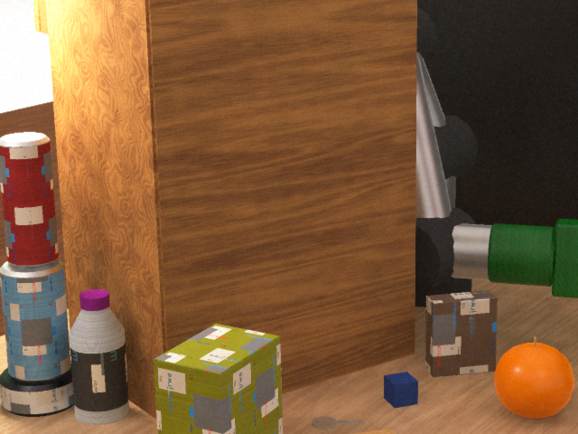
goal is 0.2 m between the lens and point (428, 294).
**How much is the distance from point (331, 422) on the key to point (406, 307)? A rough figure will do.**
Approx. 0.2 m.

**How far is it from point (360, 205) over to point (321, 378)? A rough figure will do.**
Approx. 0.2 m.

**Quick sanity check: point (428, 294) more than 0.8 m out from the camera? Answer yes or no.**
Yes.

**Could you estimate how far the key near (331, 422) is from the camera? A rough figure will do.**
Approx. 1.3 m.

